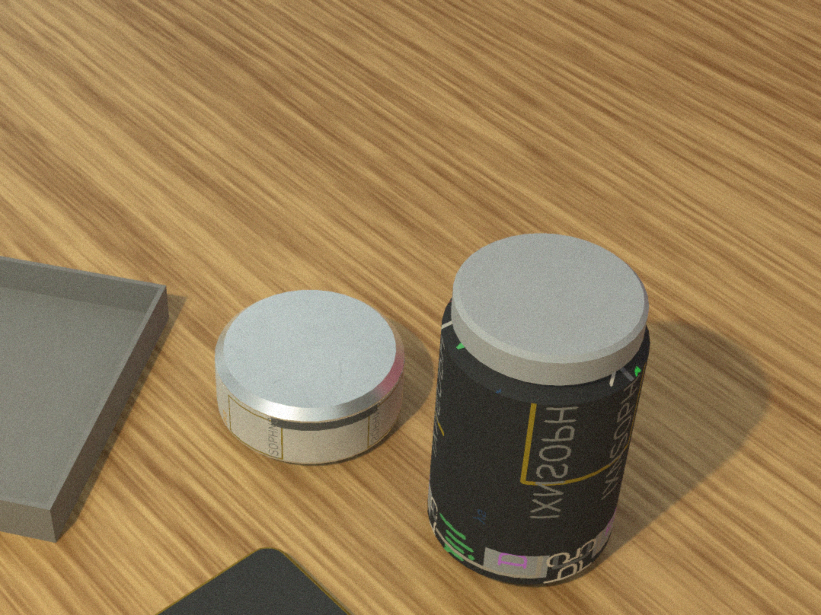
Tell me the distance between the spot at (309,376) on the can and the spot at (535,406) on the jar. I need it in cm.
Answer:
14.3
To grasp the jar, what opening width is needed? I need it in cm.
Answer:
7.6
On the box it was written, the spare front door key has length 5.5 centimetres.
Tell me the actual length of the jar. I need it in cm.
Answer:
14.3
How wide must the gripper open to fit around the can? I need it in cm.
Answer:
8.2
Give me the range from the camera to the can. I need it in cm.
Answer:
65.4
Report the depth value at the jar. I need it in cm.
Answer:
54
